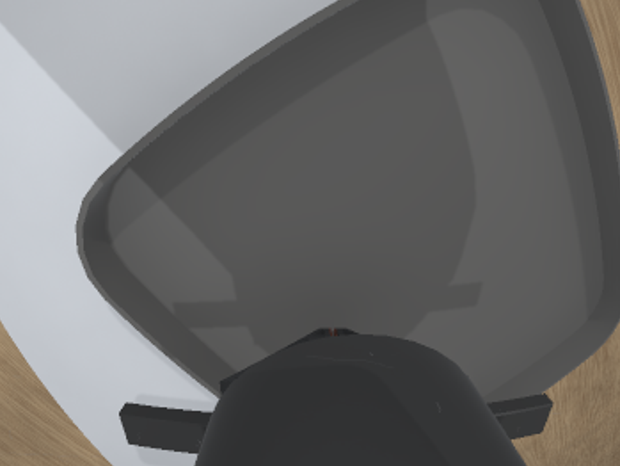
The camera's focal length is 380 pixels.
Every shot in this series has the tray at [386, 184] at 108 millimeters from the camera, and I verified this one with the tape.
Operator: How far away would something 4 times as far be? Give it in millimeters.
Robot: 432
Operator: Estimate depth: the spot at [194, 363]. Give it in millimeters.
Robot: 112
